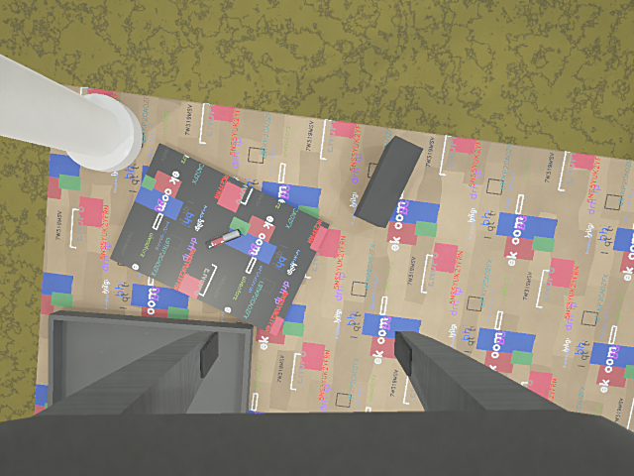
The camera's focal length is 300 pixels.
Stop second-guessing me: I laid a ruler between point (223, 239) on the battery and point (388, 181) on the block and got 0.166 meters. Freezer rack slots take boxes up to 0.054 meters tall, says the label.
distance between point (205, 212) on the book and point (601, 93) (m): 1.032
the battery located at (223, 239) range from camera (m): 0.289
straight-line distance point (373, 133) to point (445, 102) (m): 0.599
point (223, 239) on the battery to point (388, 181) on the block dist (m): 0.166
